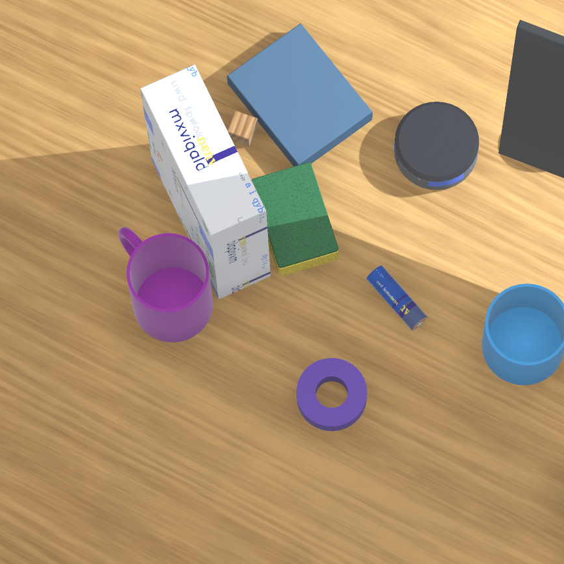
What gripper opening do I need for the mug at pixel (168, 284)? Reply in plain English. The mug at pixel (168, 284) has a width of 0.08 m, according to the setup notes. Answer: According to the information above, 0.08 m.
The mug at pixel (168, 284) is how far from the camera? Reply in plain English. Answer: The camera is 3.29 m from the mug at pixel (168, 284).
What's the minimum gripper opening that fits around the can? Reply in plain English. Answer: 0.08 m wide.
